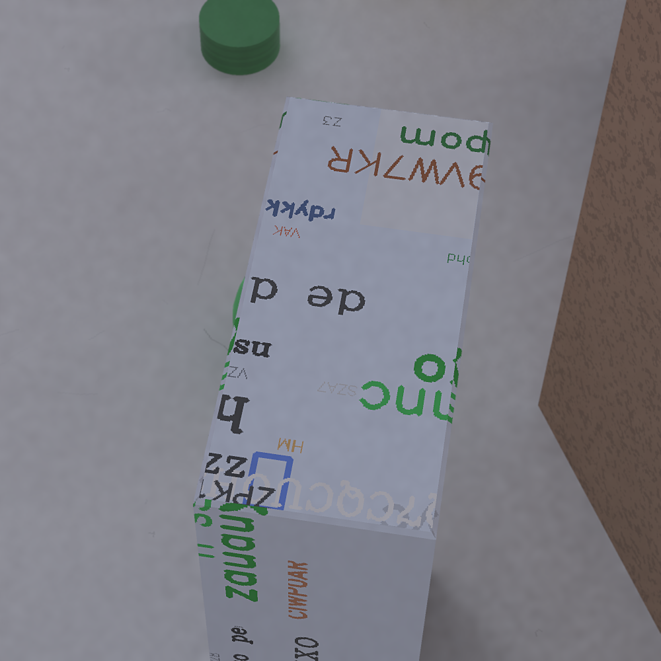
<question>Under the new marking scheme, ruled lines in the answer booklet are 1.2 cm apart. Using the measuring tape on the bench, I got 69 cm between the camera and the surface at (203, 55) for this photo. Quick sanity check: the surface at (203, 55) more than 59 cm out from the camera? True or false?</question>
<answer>true</answer>
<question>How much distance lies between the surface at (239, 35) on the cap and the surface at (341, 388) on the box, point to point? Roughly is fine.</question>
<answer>36 cm</answer>
